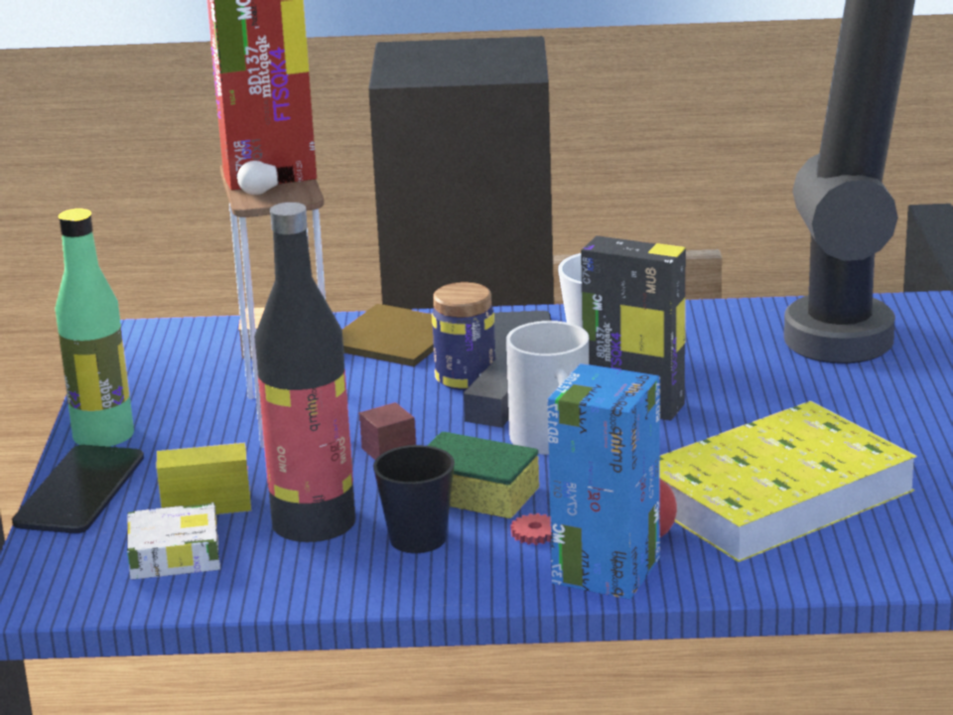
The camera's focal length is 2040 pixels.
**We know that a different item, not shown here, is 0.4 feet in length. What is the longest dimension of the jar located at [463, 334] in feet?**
approximately 0.4 feet

